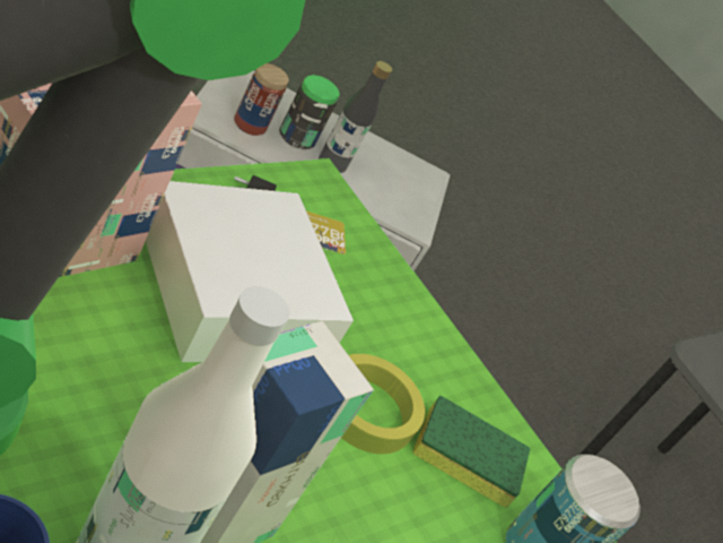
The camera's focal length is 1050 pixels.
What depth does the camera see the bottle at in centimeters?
62.2

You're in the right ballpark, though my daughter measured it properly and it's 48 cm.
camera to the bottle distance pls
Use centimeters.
48

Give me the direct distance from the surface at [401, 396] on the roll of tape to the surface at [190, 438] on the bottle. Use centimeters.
32.4

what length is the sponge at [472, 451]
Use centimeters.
8.2

